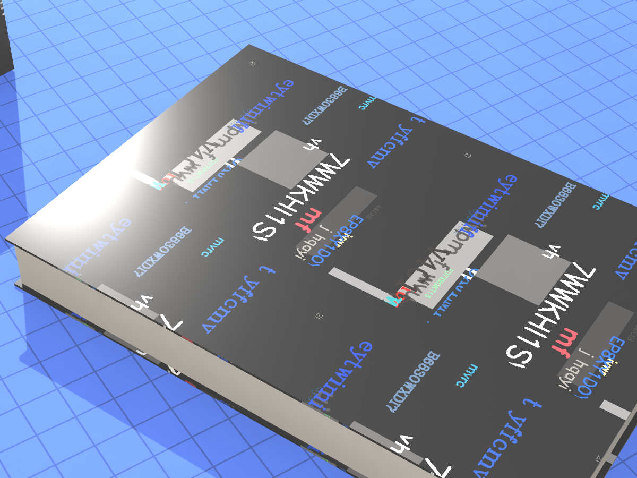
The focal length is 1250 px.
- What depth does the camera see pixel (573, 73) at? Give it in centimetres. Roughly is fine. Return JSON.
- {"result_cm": 50}
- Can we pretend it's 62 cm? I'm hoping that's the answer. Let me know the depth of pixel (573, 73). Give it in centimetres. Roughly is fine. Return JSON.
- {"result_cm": 50}
